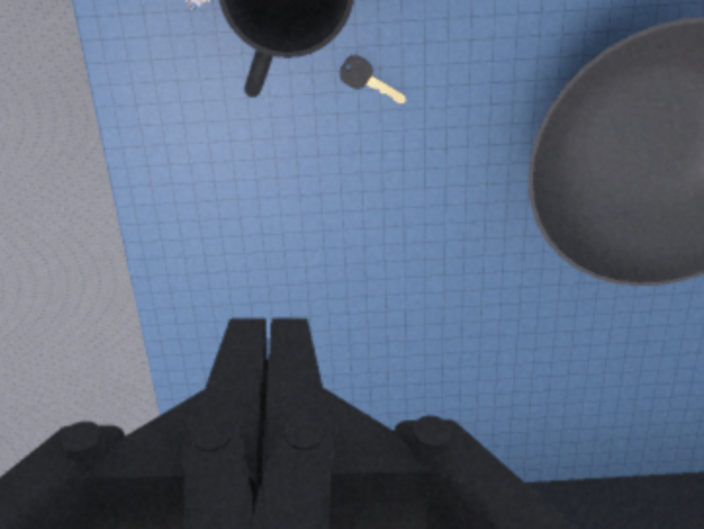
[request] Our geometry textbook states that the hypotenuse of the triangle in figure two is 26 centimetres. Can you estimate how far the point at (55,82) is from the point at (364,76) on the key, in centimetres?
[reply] 79 centimeters.
